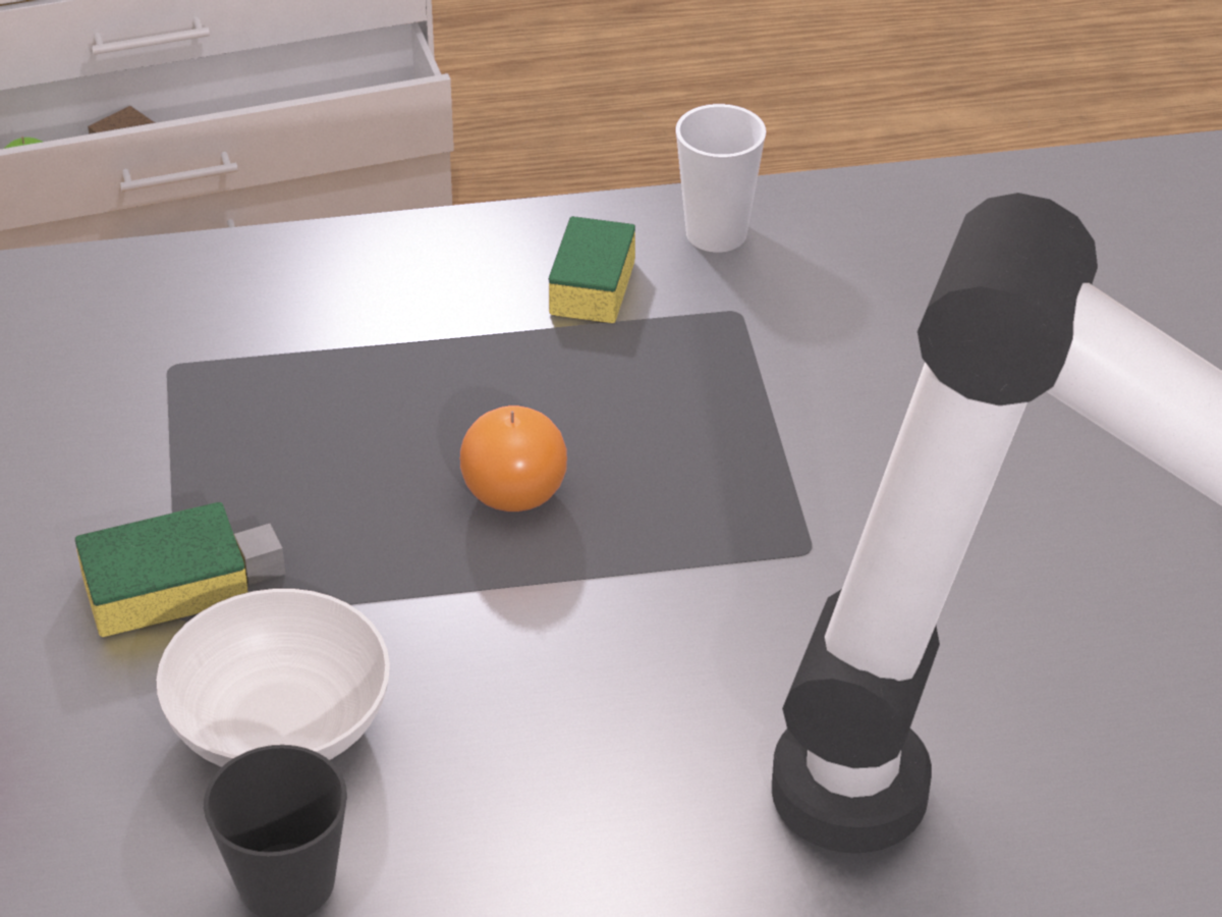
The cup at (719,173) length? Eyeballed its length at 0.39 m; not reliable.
0.12 m

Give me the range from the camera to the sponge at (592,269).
2.05 m

